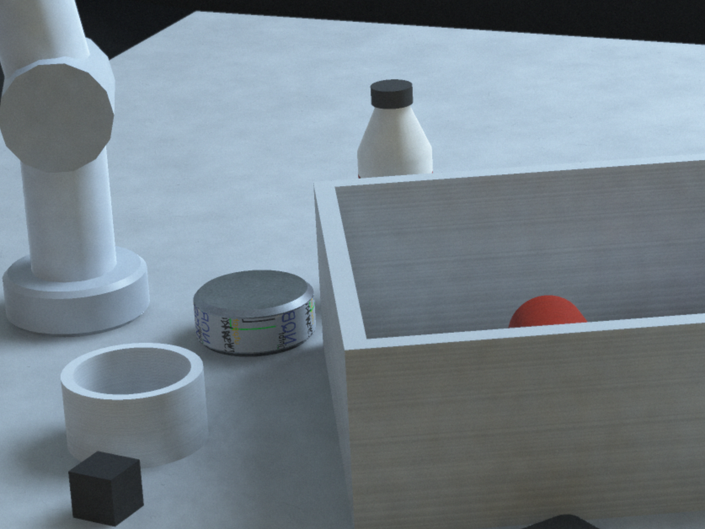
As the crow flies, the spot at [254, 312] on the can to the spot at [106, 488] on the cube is 26 centimetres.
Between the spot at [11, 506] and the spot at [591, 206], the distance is 46 centimetres.
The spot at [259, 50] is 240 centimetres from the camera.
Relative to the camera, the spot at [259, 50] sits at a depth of 240 centimetres.
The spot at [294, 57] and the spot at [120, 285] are 68 centimetres apart.
